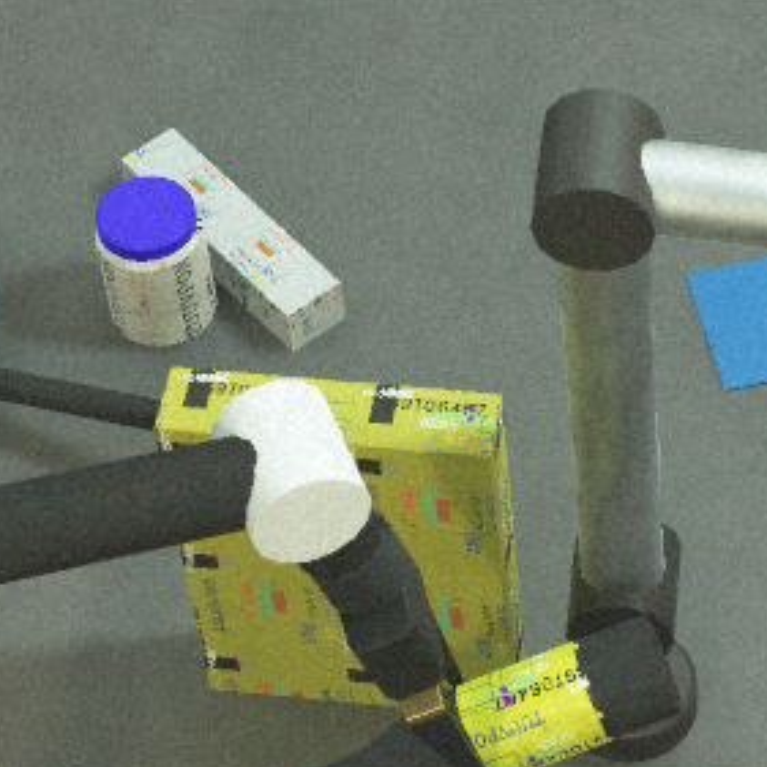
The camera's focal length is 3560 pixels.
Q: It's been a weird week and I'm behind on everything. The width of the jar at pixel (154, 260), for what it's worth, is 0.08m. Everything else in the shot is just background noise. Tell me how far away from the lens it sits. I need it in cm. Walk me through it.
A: Actual size = 8.0 cm (your figure)
Endpoints: (101, 271), (206, 250)
Size in the image = √((206 - 101)² + (271 - 250)²) = 107 px
Depth = focal length · actual size / size in the image = 3560 · 8.0 / 107 = 266.2 cm
